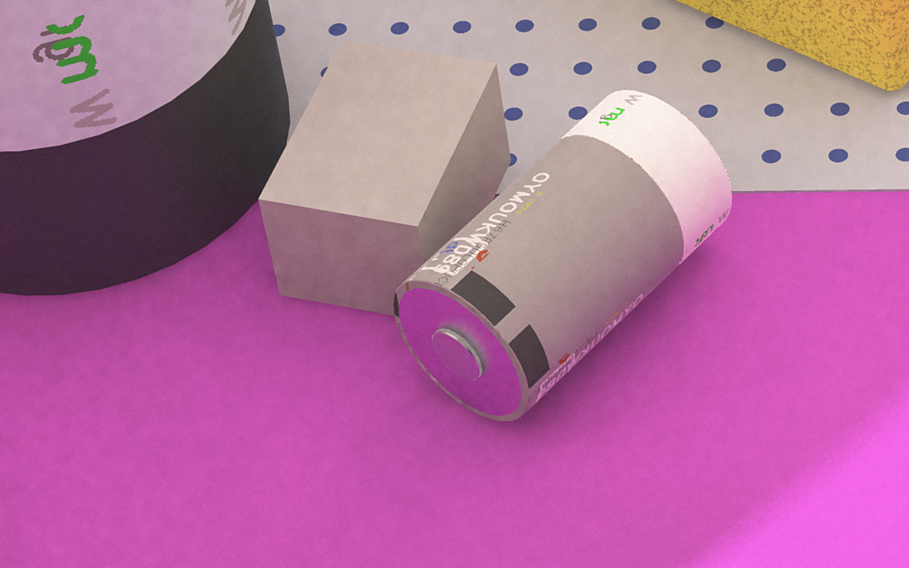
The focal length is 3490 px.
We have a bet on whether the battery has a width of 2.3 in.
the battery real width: 1.3 in.
